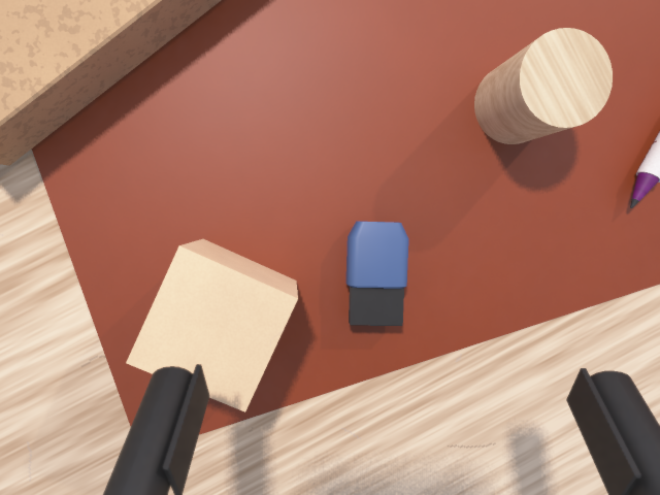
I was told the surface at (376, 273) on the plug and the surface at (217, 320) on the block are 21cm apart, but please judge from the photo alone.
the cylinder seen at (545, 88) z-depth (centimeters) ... 14.8
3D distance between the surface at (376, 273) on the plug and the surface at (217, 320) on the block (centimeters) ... 6.2
